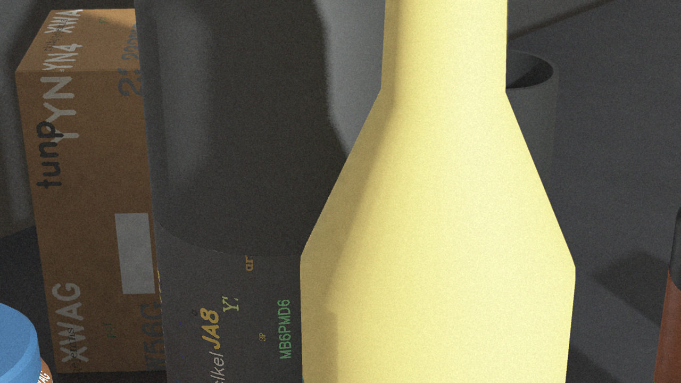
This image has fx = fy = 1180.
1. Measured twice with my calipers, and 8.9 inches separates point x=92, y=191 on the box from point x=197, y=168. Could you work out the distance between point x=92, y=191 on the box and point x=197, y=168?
8.9 inches
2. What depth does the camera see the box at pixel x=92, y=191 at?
approximately 27.2 inches
